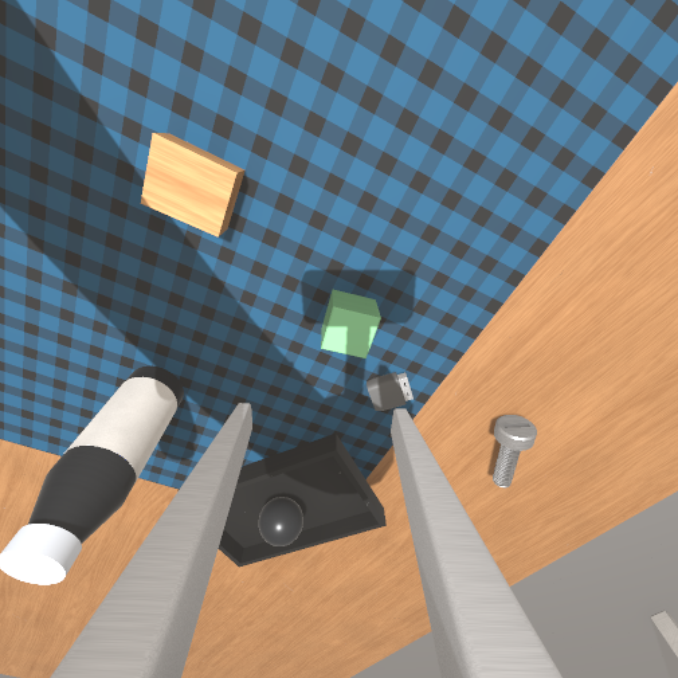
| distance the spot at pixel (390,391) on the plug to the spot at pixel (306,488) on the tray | 14.5 cm. |
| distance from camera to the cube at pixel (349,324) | 22.4 cm. |
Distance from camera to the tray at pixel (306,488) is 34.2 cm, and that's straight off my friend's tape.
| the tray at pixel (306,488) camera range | 34.2 cm. |
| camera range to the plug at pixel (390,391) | 27.4 cm. |
